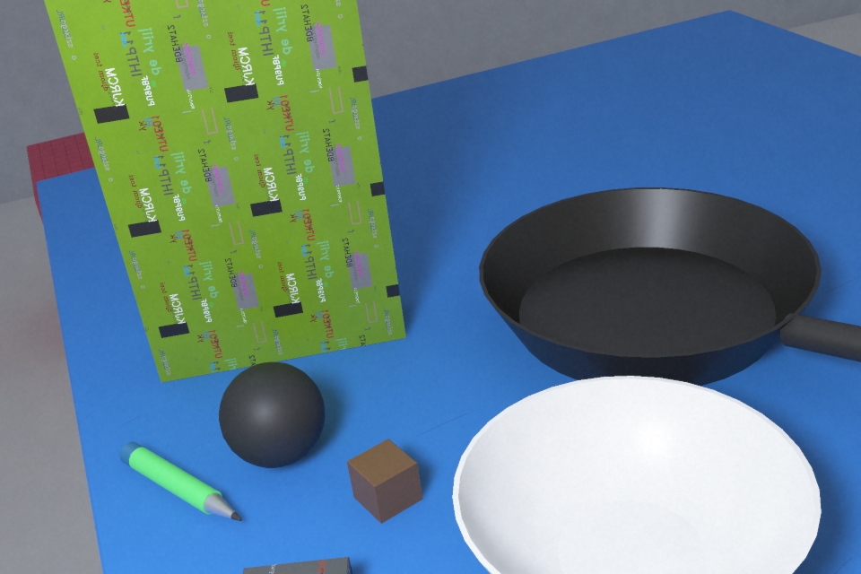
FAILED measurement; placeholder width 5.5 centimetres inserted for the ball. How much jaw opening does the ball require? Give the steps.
Distance ≈ 62.7 cm
Edge pixels: (219, 415), (324, 415)
Size in pixels = 324 − 219 = 105 px
Focal length ≈ 1010 px
Actual size = distance × size in pixels ÷ focal length = 62.7 × 105 ÷ 1010 = 6.5 cm
